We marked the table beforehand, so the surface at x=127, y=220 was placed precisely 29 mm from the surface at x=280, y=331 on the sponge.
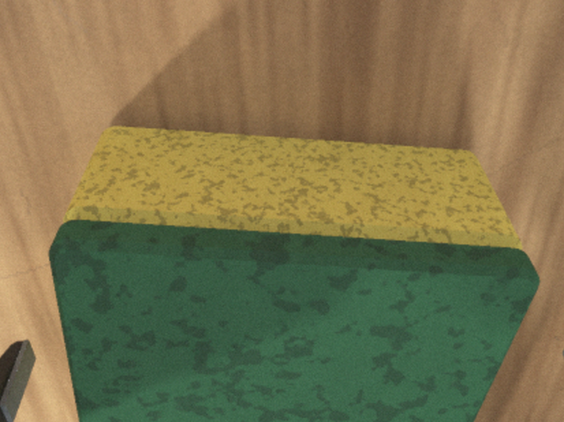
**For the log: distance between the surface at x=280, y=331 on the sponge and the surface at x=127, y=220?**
29 mm.

